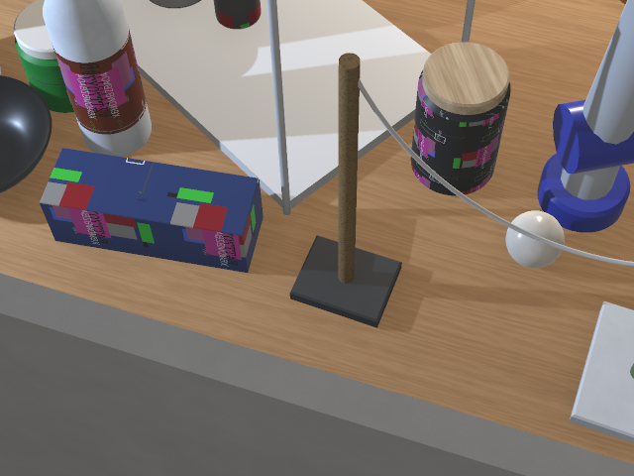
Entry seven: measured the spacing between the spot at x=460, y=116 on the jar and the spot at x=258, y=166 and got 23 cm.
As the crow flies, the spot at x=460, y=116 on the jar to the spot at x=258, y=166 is 23 cm.
